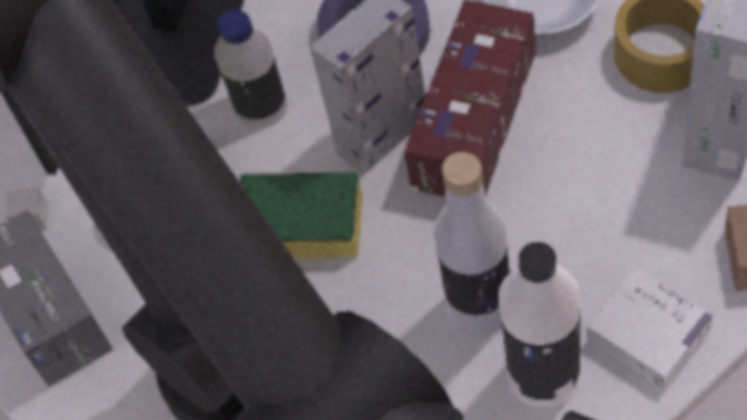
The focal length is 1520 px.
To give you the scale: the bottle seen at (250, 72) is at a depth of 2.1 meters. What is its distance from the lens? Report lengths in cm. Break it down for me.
Depth = 210.0 cm (given)
So the depth is 210.0 cm.
